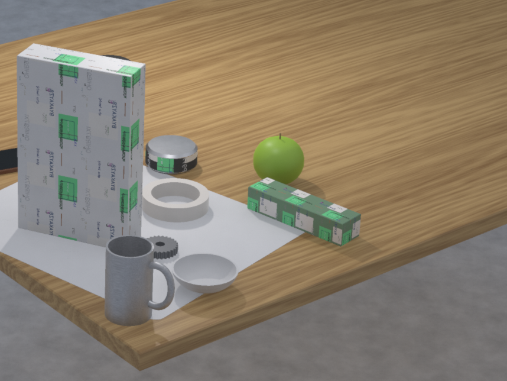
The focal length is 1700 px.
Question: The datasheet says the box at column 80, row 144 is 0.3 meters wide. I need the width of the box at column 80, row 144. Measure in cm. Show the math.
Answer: True span = 30.0 cm (given)
So the width is 30.0 cm.
